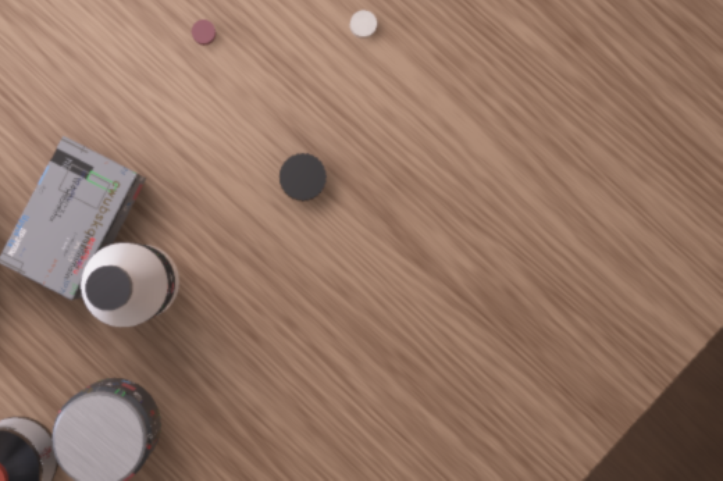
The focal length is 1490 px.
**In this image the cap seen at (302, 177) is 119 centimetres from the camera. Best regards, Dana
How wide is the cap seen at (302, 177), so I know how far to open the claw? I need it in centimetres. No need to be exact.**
roughly 4 centimetres

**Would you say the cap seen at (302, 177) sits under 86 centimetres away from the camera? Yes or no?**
no

